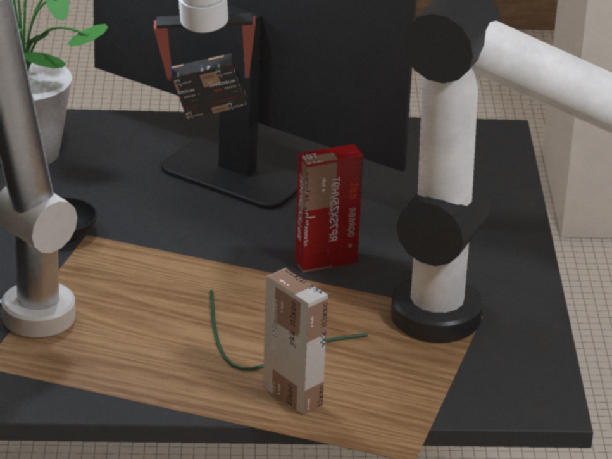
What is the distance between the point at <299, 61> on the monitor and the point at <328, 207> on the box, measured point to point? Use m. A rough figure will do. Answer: 0.3 metres
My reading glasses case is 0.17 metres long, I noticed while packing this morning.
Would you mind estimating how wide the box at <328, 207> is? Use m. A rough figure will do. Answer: 0.1 metres
